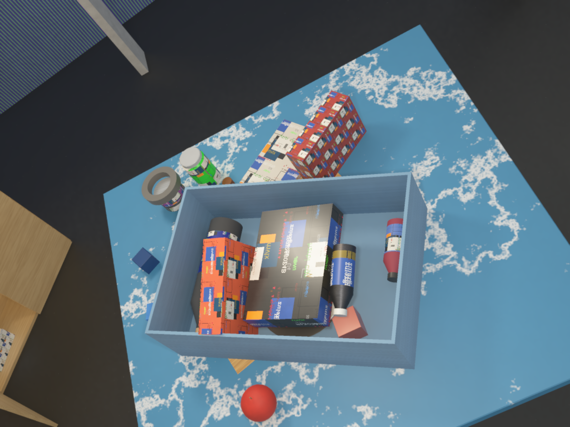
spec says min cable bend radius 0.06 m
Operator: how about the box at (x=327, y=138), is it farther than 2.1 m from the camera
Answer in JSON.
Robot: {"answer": false}
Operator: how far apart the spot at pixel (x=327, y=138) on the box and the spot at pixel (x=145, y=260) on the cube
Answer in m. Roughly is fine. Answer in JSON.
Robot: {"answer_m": 0.6}
